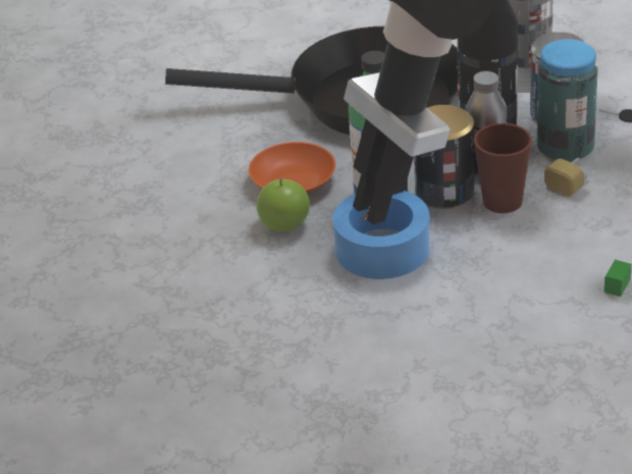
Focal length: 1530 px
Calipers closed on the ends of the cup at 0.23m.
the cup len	0.23m.
